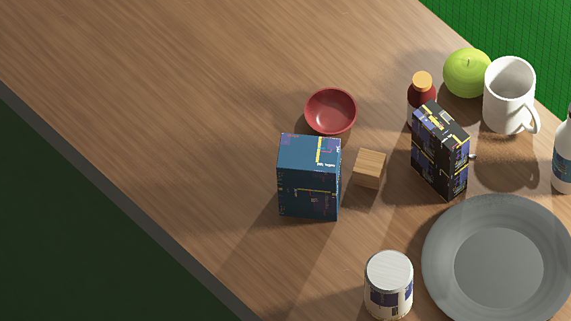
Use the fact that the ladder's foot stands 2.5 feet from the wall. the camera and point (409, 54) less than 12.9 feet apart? No
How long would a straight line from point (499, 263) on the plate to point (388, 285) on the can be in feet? 0.7
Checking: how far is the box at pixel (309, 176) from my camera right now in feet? 14.7
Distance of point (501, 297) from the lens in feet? 14.9
